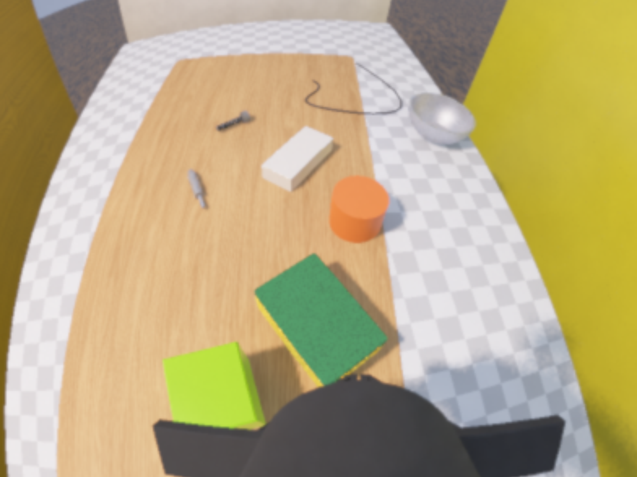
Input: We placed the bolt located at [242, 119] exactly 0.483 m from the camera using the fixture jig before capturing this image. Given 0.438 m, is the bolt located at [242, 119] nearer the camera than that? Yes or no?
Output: no
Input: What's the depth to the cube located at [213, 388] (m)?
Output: roughly 0.229 m
